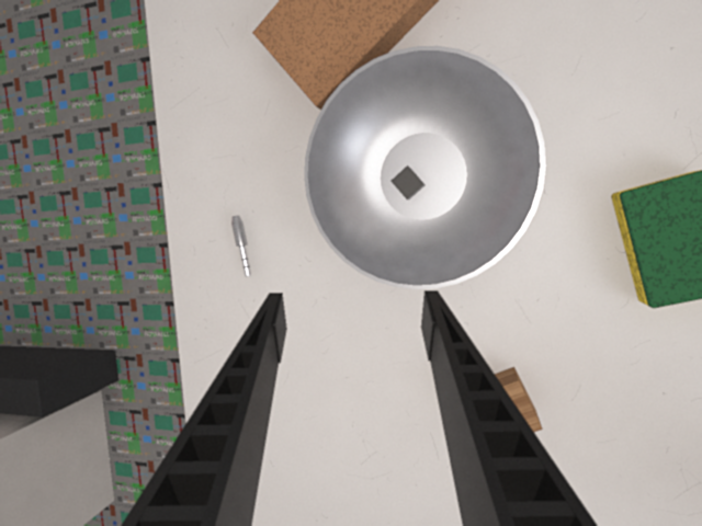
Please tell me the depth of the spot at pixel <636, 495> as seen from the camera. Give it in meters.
0.344 m
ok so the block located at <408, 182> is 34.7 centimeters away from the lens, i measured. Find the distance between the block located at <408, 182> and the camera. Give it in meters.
0.347 m
